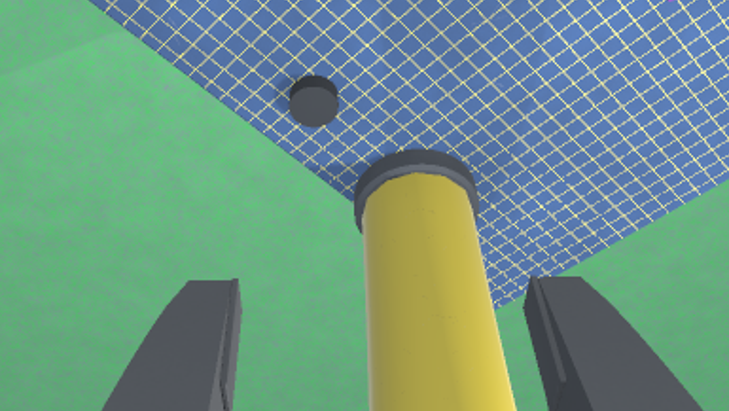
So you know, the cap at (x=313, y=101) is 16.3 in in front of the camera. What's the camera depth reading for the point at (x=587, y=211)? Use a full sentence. Measured from the camera, the point at (x=587, y=211) is 19.4 in away.
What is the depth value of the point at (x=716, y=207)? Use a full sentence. Relative to the camera, the point at (x=716, y=207) sits at a depth of 52 in.
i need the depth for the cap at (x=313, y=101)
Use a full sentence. In camera coordinates, the cap at (x=313, y=101) has a depth of 16.3 in.
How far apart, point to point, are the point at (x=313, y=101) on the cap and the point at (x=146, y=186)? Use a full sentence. The point at (x=313, y=101) on the cap and the point at (x=146, y=186) are 34.9 in apart.
